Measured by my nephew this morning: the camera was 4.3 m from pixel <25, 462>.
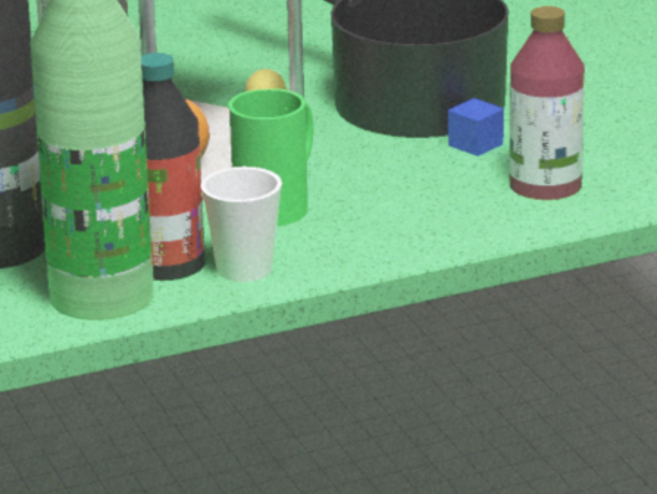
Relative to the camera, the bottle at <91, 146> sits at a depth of 2.8 m.
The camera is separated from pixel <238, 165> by 3.1 m.
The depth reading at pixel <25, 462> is 4.3 m.
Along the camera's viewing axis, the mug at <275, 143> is 3.1 m out.
